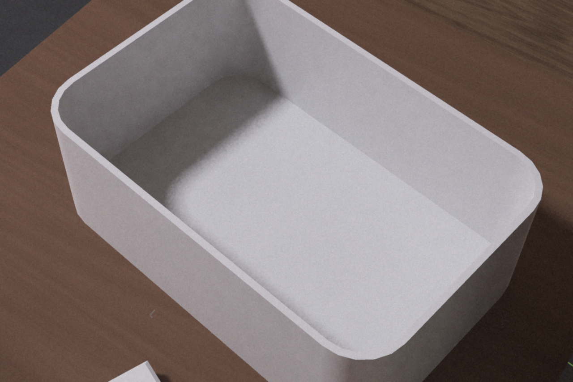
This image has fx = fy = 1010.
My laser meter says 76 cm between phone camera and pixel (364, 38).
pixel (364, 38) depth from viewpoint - 76 cm.
